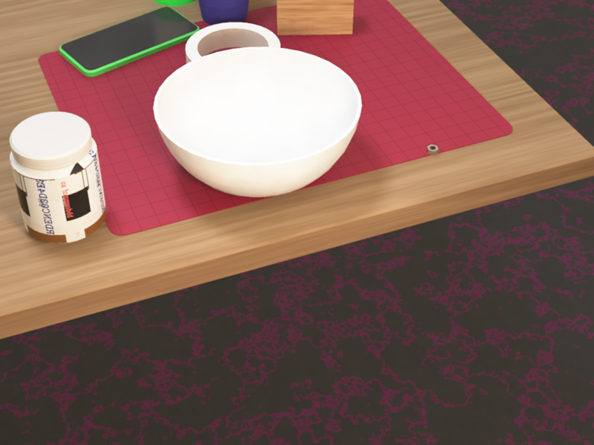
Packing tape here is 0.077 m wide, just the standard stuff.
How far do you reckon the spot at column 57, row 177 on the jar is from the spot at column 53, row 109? Approximately 0.229 m.
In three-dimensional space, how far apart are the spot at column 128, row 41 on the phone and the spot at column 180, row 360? Looks like 0.838 m.
